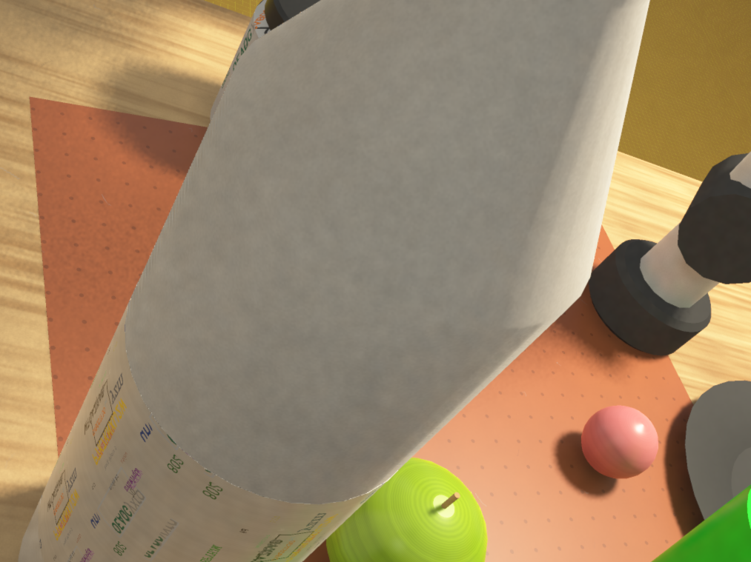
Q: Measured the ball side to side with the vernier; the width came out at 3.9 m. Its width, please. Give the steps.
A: 3.9 m can't be right, so I'll go by the picture.
Distance from the camera ≈ 48.6 cm
Edges: (581, 442), (657, 442)
Span in pixels = 657 − 581 = 76 px
Focal length ≈ 910 px
Actual span = distance from the camera × span in pixels ÷ focal length = 48.6 × 76 ÷ 910 = 4.1 cm
